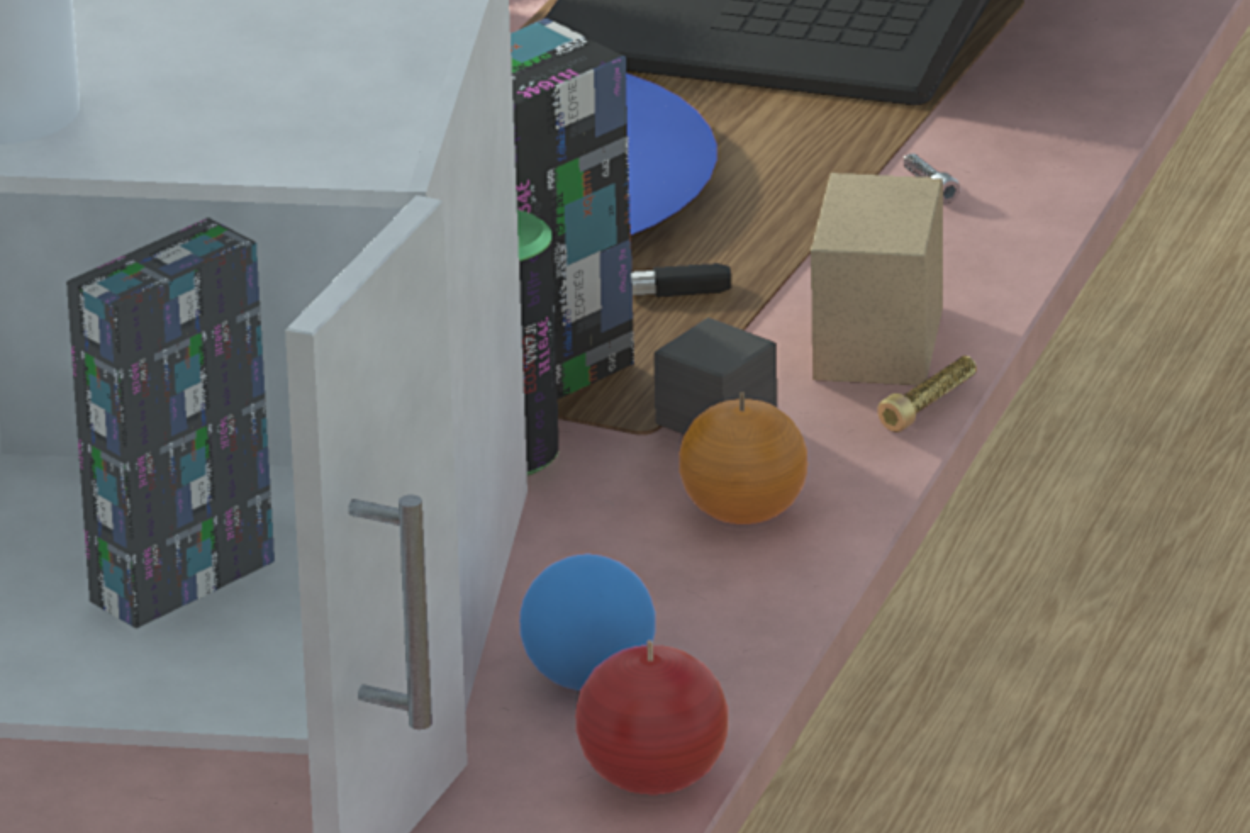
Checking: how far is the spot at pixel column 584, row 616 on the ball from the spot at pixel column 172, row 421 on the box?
About 0.23 metres.
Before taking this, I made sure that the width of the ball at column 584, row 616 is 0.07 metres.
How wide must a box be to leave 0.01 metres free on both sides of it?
That comes to 0.09 metres.
